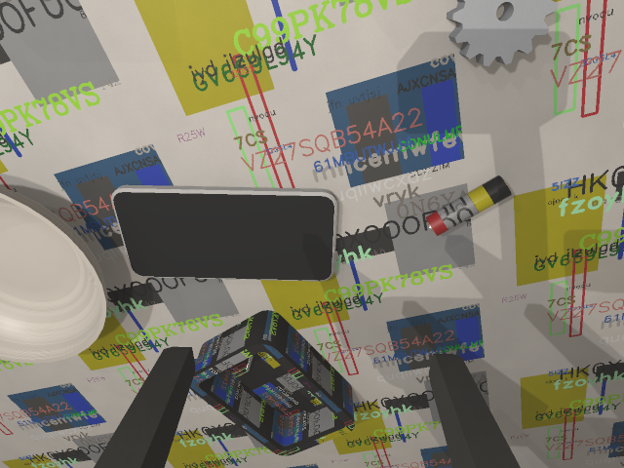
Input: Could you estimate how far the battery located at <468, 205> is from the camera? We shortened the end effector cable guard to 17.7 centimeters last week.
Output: ~24 centimeters
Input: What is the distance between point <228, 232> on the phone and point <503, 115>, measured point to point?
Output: ~18.1 centimeters
